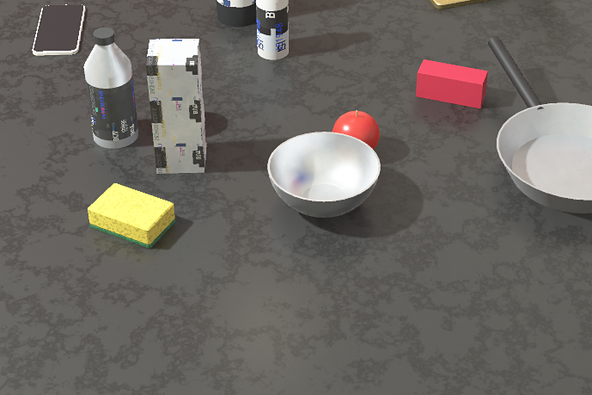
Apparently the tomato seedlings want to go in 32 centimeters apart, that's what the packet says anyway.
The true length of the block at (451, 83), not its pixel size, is 11 centimeters.
